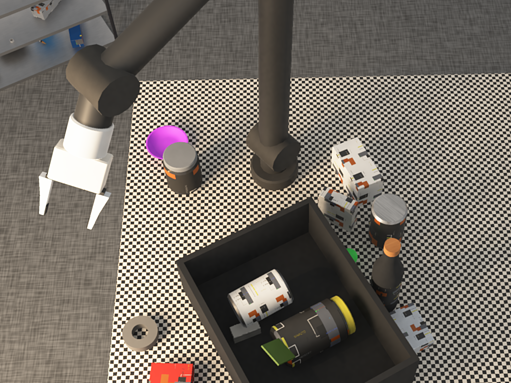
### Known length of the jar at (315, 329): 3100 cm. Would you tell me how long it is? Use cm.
I think there's been a mix-up: it looks like 14 cm, not 3100 cm.

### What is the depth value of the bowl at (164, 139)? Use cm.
195 cm

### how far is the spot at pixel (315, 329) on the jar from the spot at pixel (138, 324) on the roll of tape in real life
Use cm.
36 cm

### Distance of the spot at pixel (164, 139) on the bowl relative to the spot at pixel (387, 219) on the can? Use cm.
56 cm

